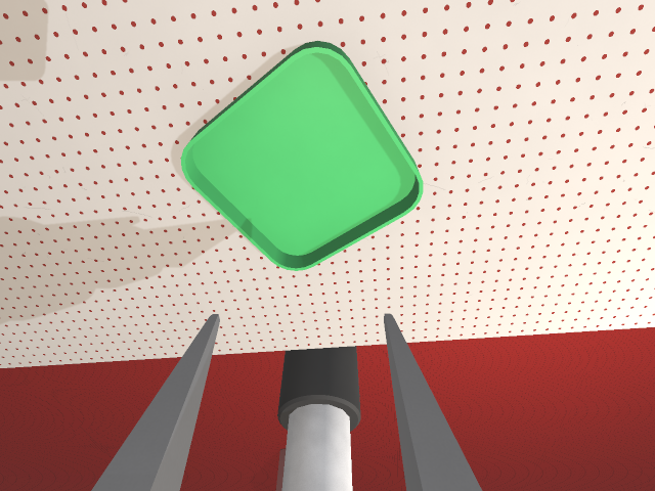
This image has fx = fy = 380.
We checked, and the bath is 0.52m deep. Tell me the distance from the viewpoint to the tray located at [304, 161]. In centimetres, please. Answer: 24.4 centimetres.
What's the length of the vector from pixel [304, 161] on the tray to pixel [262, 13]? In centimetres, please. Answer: 8.3 centimetres.
